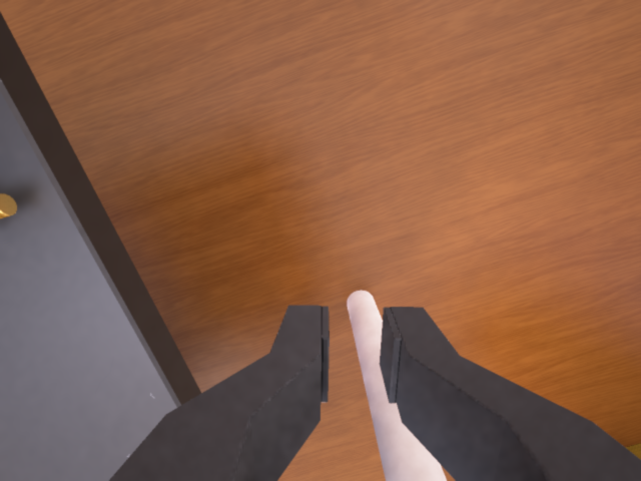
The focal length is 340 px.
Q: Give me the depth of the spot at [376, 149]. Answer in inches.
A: 39 inches
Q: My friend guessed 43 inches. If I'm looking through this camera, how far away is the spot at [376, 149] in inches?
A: 39 inches
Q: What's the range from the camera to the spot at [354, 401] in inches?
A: 48.2 inches
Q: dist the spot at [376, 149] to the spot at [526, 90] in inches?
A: 17.6 inches
